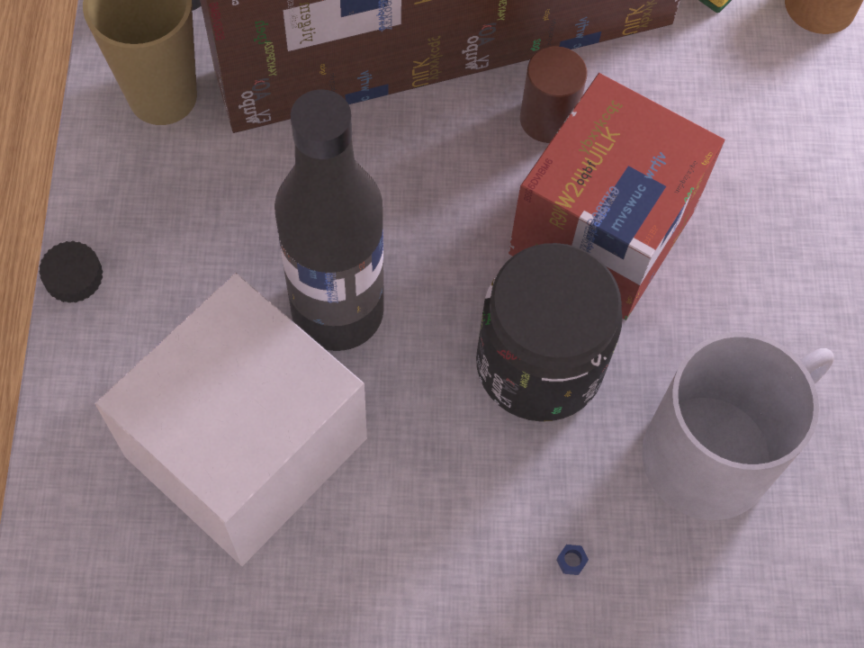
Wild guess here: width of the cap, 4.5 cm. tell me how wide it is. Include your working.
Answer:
Depth ≈ 87.9 cm
Endpoints: (43, 283), (98, 260)
Size in pixels = √((98 - 43)² + (283 - 260)²) = 60 px
Focal length ≈ 1370 px
Real size = depth × size in pixels / focal length = 87.9 × 60 / 1370 = 3.8 cm
